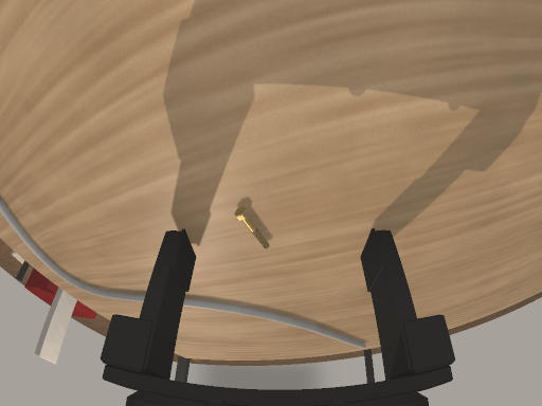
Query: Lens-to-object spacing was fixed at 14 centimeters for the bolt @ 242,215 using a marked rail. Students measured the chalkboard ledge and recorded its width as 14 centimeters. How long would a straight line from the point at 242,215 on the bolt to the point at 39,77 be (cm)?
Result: 13.5 cm
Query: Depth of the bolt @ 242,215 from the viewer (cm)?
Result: 14 cm
